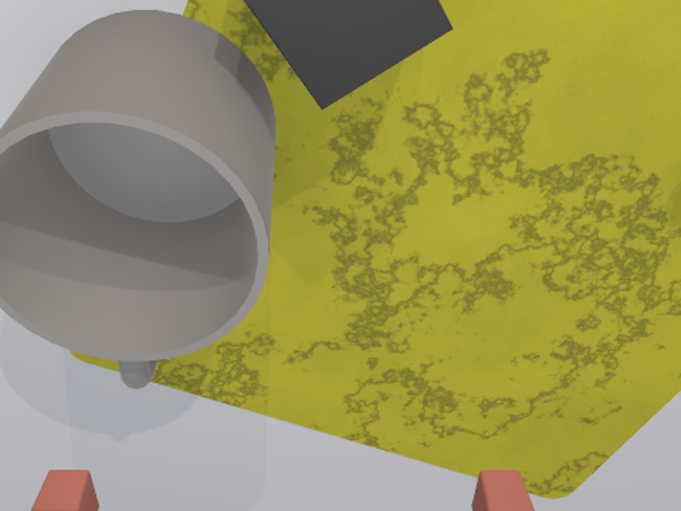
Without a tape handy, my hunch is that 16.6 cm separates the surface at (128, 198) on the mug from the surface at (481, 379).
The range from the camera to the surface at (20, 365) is 33.5 cm.
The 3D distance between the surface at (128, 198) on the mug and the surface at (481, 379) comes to 18.4 cm.
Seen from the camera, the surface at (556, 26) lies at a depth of 25.3 cm.
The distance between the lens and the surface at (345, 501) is 40.5 cm.
